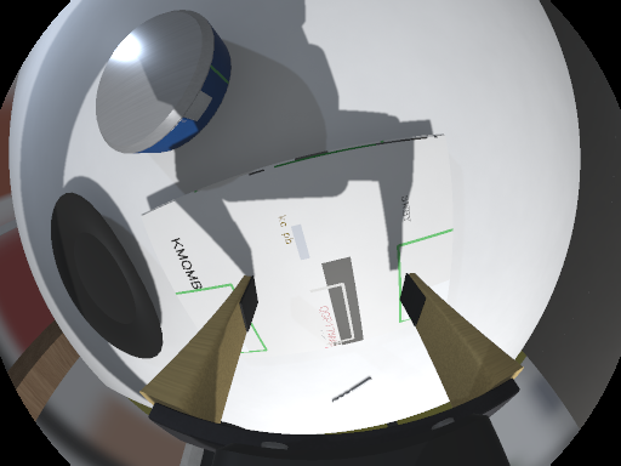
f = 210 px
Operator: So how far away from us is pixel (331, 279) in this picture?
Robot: 0.116m
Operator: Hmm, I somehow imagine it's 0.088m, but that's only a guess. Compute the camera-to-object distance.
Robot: 0.116m
